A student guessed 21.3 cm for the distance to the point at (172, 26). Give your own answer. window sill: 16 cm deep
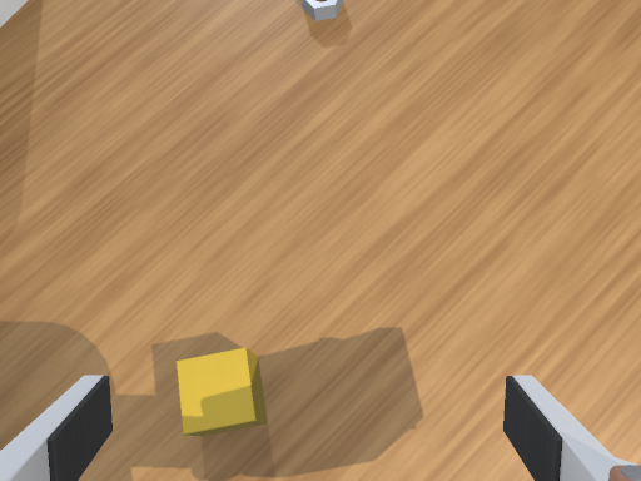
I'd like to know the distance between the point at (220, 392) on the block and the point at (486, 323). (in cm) 9.7
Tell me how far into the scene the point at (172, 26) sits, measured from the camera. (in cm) 27.1
